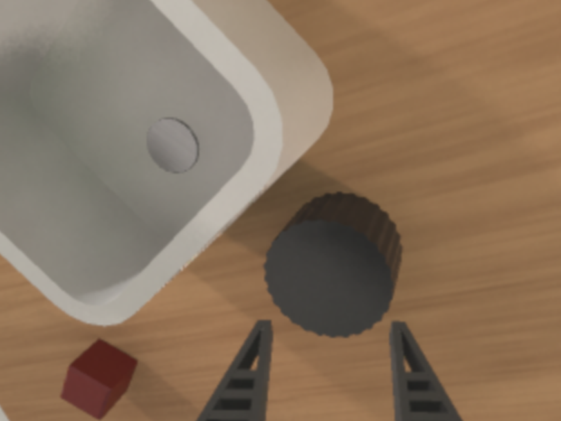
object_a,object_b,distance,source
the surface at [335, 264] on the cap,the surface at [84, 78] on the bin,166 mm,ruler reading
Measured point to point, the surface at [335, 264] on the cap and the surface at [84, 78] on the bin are 166 mm apart.
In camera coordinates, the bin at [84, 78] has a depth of 265 mm.
